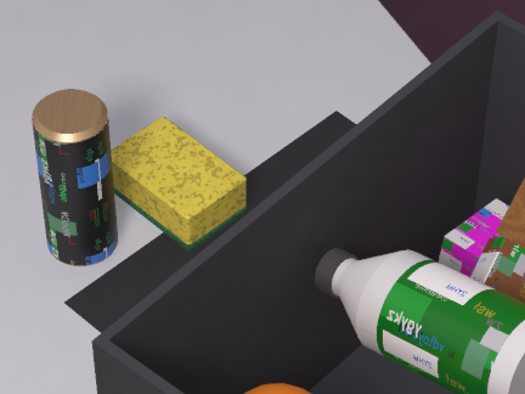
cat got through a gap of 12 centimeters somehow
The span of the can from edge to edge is 5.2 centimeters.
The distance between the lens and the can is 140.1 centimeters.
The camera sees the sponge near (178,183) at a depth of 147.7 centimeters.
